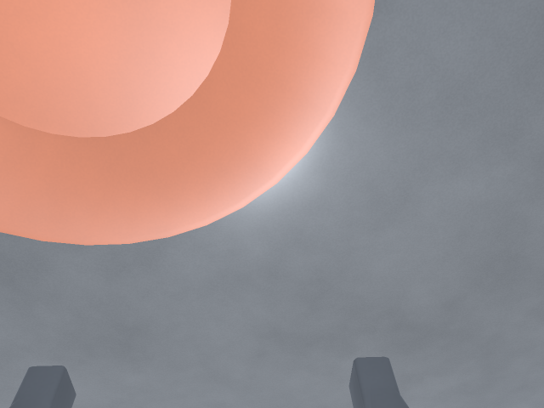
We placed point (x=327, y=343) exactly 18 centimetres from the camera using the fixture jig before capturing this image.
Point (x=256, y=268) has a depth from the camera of 15.2 centimetres.
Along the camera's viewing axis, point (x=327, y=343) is 18 centimetres out.
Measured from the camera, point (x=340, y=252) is 14.9 centimetres away.
